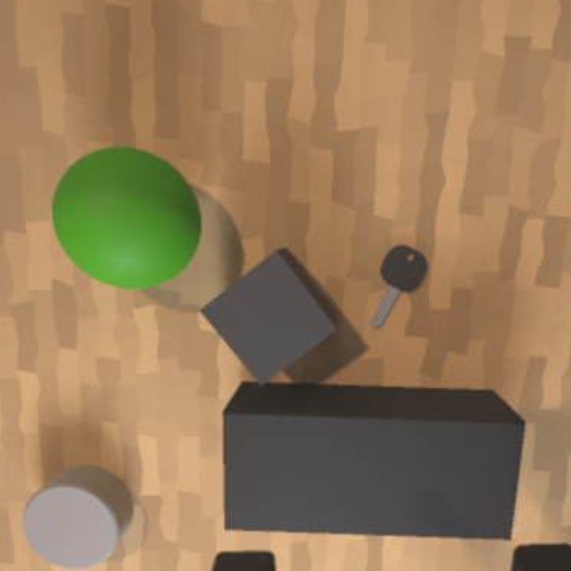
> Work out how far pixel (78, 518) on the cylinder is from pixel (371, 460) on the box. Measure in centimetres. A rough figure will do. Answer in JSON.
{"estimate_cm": 15}
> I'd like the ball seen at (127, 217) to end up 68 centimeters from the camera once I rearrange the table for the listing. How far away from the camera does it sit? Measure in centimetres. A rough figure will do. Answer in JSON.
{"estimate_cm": 18}
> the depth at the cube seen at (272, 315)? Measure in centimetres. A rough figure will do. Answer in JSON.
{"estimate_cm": 20}
